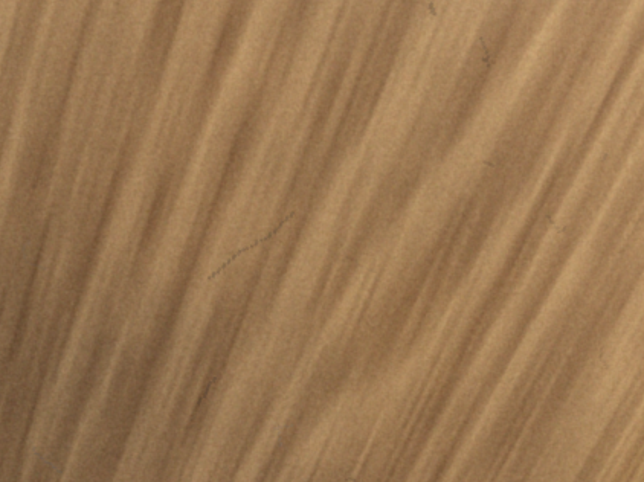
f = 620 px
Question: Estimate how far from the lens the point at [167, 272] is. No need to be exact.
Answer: Roughly 5 inches.

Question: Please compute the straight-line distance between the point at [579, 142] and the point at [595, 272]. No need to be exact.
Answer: Roughly 1 inch.

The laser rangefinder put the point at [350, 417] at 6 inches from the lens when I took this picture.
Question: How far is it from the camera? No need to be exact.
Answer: According to the information above, 6 inches.

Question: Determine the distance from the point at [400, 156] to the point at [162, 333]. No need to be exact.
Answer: 3 inches

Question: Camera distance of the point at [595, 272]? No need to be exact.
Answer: The camera is 5 inches from the point at [595, 272].

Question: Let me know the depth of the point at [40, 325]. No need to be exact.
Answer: 6 inches from the camera.

